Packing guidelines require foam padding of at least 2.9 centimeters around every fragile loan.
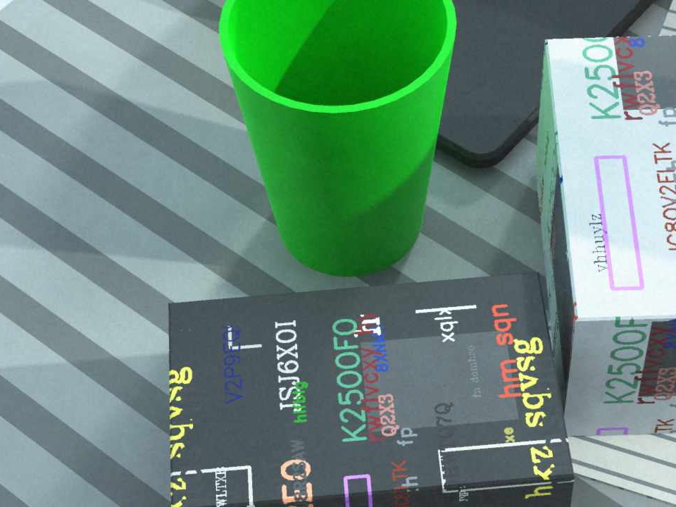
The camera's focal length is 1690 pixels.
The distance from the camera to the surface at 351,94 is 64.7 centimeters.
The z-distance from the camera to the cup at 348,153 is 57.2 centimeters.
